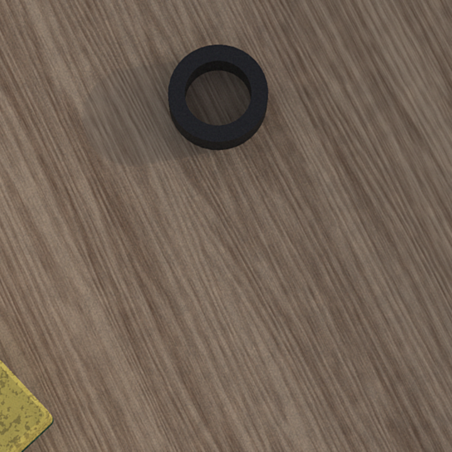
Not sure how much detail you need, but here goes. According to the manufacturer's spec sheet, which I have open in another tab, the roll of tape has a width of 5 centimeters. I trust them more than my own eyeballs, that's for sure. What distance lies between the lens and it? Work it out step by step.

True size = 5.0 cm (from the question)
Edges: (168, 97), (267, 97)
Size in the image = 267 - 168 = 99 px
Focal length ≈ 2150 px
Depth = focal length × true size / size in the image = 2150 × 5.0 / 99 = 108.6 cm
